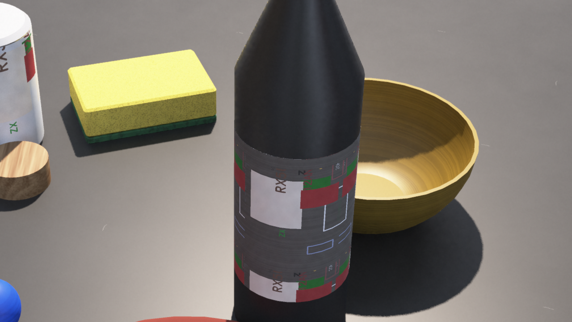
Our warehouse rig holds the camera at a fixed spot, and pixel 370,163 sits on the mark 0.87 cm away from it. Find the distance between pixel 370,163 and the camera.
0.87 cm can't be right. It looks like about 0.87 m.

